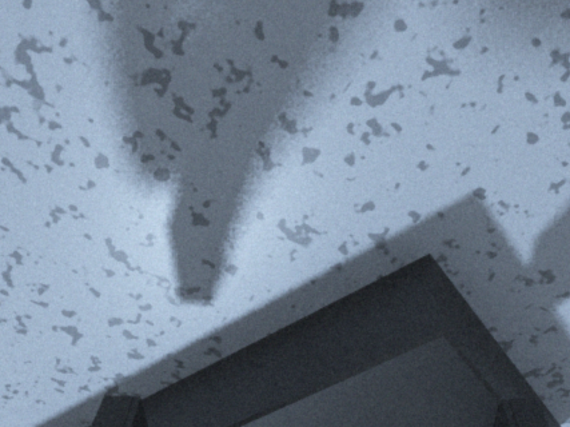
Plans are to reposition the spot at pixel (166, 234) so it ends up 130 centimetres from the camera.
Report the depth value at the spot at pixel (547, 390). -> Approx. 14.6 centimetres
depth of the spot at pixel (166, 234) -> Approx. 12.8 centimetres
